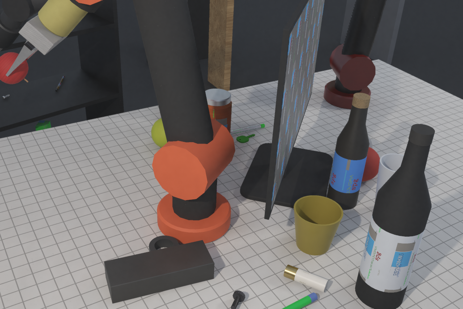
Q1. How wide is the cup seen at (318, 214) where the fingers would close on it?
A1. 0.073 metres

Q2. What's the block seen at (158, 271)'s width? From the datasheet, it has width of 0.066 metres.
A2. 0.066 metres

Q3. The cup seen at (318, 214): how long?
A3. 0.104 metres

